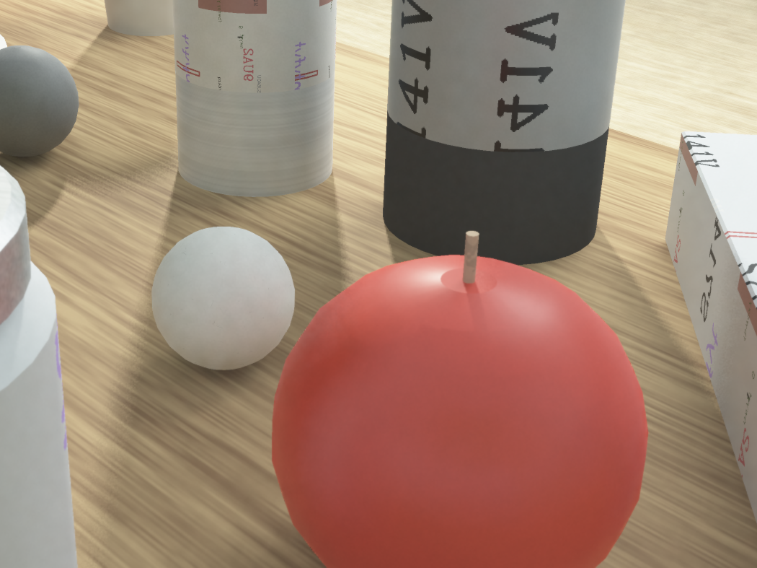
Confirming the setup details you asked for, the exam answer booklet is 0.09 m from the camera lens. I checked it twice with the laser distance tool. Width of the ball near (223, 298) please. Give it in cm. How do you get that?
Distance from the camera ≈ 34.7 cm
Opposite edges: (172, 247), (273, 348)
Size in the image = √((273 − 172)² + (348 − 247)²) = 143 px
Focal length ≈ 1280 px
Real size = distance from the camera × size in the image ÷ focal length = 34.7 × 143 ÷ 1280 = 3.9 cm
